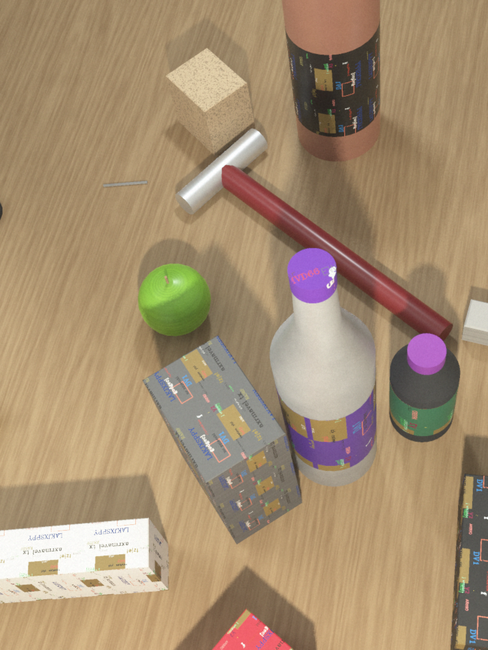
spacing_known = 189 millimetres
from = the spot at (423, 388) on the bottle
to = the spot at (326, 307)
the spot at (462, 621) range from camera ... 687 millimetres
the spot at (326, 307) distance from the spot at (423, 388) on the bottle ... 189 millimetres
